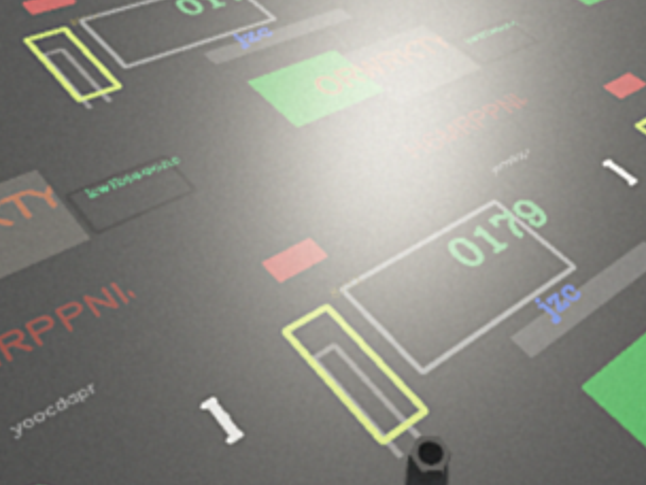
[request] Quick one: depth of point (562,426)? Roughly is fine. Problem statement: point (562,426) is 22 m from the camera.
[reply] 22 m can't be right. It looks like about 22 centimeters.
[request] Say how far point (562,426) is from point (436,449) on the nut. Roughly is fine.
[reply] about 4 centimeters
